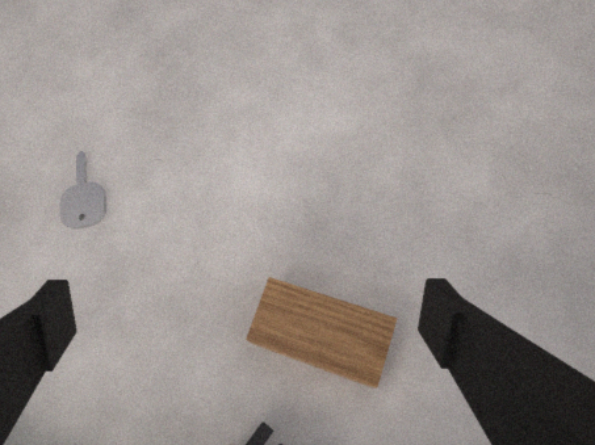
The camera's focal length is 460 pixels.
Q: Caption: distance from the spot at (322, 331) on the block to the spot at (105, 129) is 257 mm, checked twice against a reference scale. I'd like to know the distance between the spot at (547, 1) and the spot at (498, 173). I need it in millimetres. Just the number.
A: 159
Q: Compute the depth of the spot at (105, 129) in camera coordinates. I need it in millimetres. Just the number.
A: 388
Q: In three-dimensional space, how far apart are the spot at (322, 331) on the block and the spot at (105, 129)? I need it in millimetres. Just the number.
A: 257
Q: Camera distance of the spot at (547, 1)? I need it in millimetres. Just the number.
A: 392
